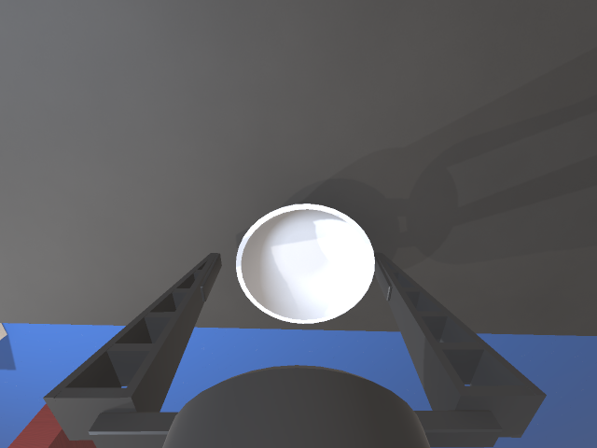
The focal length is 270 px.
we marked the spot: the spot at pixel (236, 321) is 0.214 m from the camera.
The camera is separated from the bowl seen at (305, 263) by 0.189 m.
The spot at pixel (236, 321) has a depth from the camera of 0.214 m.
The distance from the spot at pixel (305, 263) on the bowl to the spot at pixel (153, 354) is 0.11 m.
